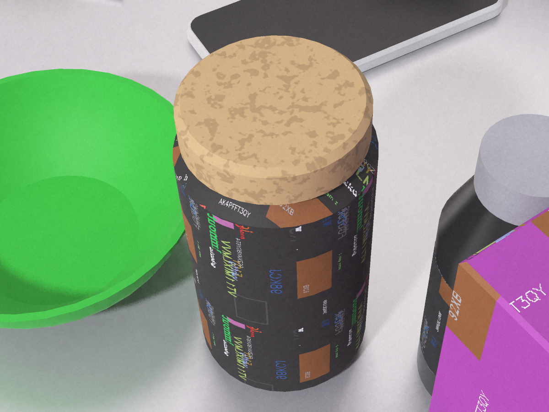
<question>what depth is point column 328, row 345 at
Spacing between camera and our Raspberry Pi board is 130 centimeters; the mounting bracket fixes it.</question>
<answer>approximately 31.2 centimeters</answer>
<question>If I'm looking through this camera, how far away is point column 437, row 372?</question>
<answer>approximately 17.8 centimeters</answer>
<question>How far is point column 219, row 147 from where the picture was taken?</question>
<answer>approximately 24.8 centimeters</answer>
